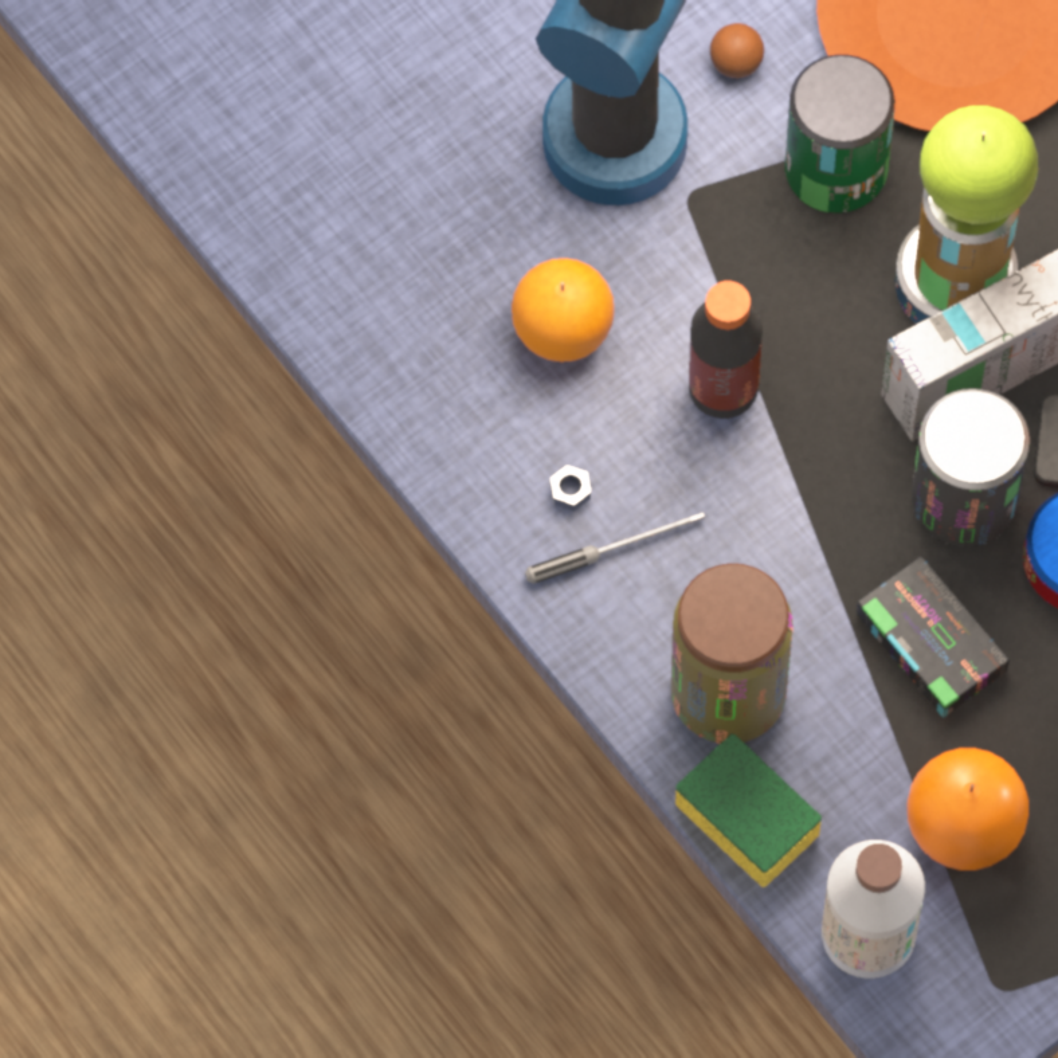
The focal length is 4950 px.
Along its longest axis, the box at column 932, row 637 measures 0.1 m.
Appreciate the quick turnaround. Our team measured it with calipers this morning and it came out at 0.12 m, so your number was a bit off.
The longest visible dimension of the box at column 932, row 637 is 0.12 m.
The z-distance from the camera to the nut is 4.14 m.
